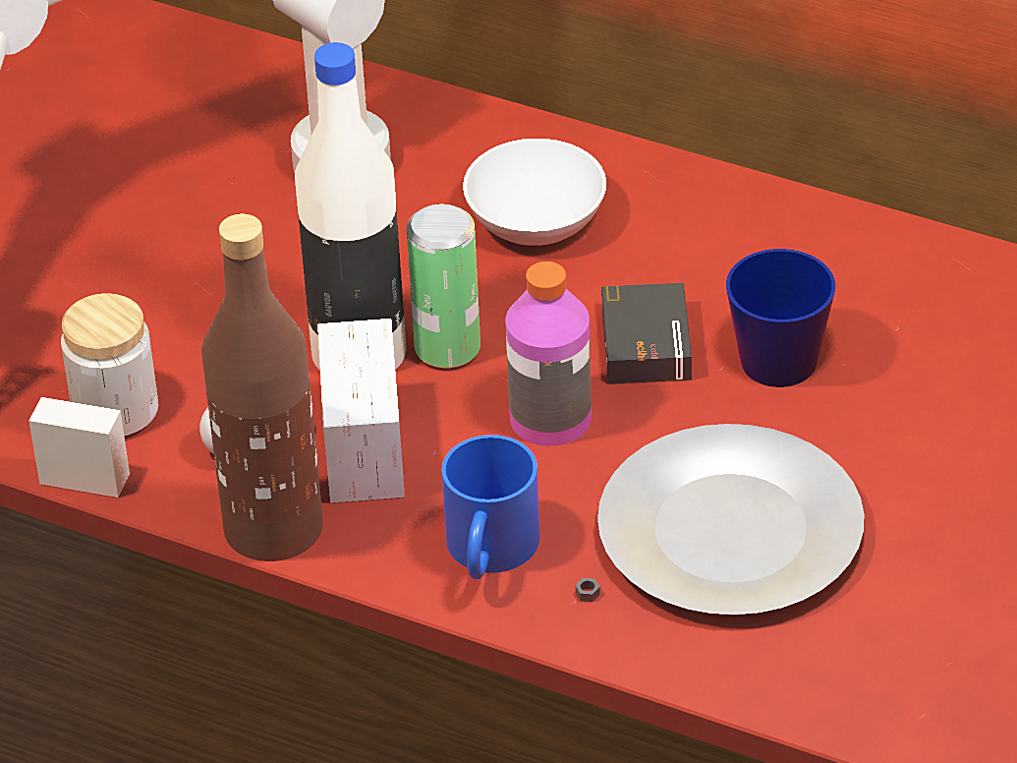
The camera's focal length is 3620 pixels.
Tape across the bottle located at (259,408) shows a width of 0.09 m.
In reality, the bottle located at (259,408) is 0.09 m wide.
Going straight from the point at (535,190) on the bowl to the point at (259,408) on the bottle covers 0.59 m.
